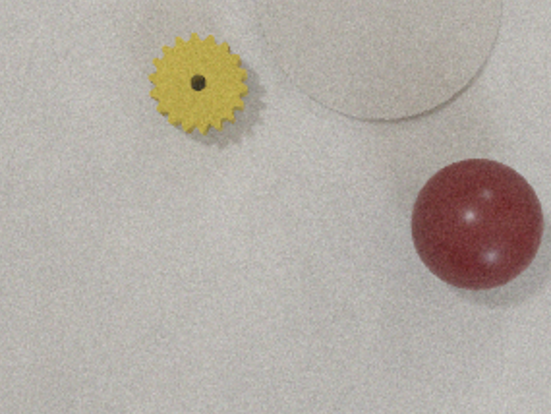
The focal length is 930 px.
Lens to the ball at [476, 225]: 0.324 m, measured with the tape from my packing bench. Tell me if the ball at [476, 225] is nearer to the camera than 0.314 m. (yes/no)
no

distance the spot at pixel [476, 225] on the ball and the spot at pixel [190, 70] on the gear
0.121 m

